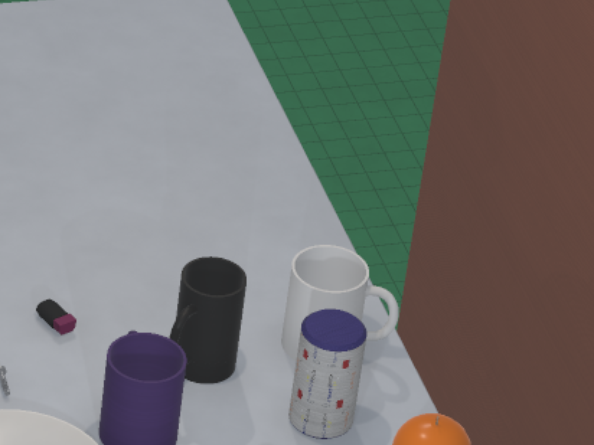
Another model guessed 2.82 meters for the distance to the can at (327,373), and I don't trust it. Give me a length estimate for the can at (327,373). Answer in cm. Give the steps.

Depth ≈ 403.7 cm
Endpoints: (318, 436), (336, 310)
Span in the image = sqrt((336 - 318)^2 + (436 - 310)^2) = 127 px
Focal length ≈ 4030 px
Real span = depth * span in the image / focal length = 403.7 * 127 / 4030 = 12.7 cm
